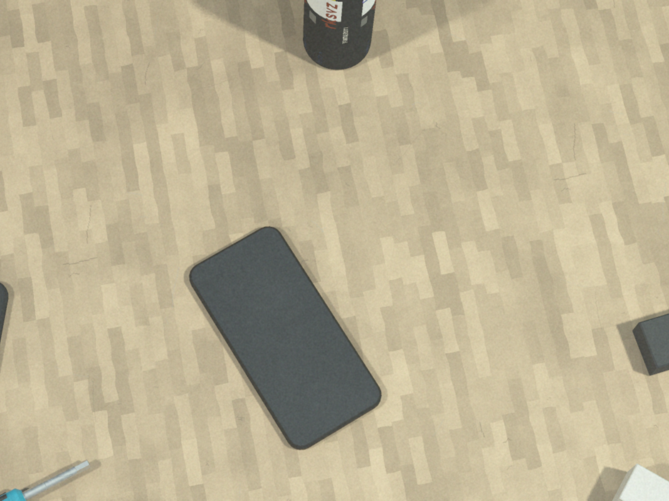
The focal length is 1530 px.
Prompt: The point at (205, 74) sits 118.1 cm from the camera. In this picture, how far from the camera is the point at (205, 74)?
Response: 118.1 cm

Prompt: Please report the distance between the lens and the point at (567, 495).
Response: roughly 108.6 cm

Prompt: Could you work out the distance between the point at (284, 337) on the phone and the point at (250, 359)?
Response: roughly 2.9 cm

